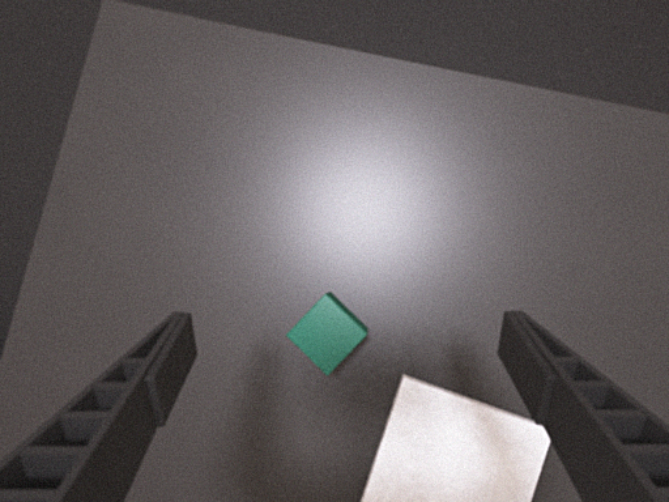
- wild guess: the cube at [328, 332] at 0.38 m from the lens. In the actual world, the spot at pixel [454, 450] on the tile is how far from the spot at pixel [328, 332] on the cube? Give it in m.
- 0.1 m
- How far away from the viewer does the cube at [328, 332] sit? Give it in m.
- 0.24 m
